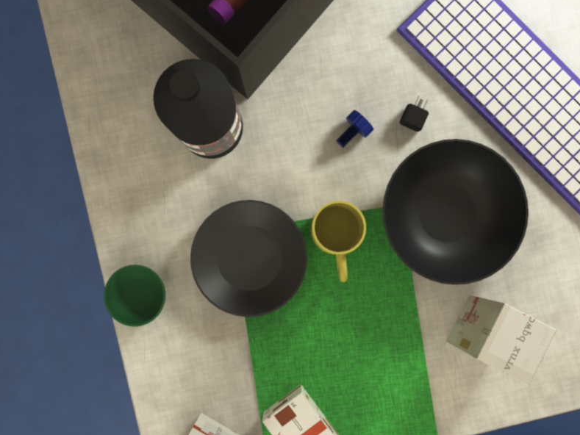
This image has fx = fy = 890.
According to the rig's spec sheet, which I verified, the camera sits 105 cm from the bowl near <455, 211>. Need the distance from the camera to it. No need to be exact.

105 cm

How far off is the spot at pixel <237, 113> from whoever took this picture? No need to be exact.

about 96 cm

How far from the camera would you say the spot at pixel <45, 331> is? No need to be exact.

about 179 cm

